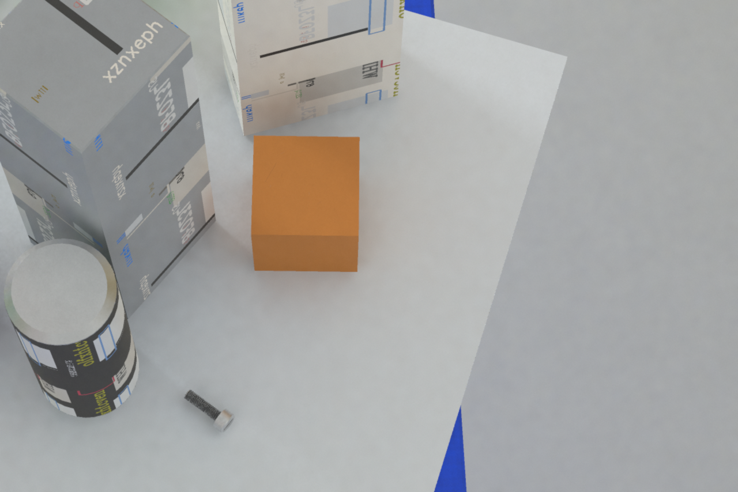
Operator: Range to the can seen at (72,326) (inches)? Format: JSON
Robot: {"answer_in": 38.9}
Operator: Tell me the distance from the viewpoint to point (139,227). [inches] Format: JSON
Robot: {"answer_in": 41.2}
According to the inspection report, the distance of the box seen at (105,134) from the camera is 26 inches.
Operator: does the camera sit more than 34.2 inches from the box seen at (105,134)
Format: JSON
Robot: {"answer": false}
